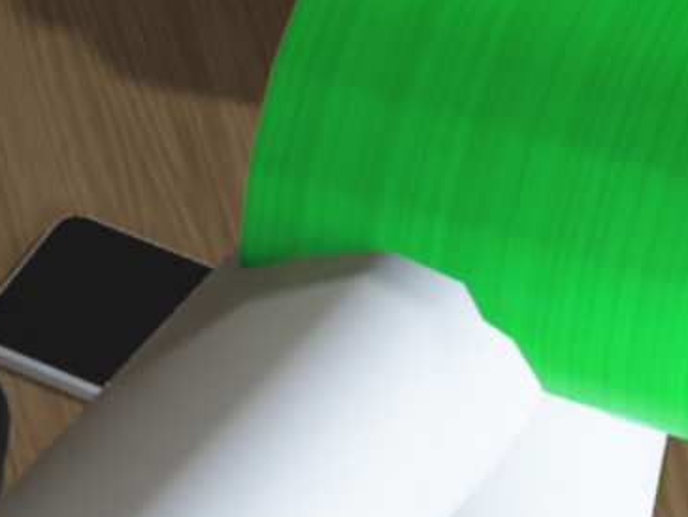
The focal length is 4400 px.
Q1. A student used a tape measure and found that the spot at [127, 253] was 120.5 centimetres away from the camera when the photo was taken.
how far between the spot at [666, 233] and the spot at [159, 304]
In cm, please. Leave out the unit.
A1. 45.1

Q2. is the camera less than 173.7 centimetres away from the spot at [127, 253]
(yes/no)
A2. Yes.

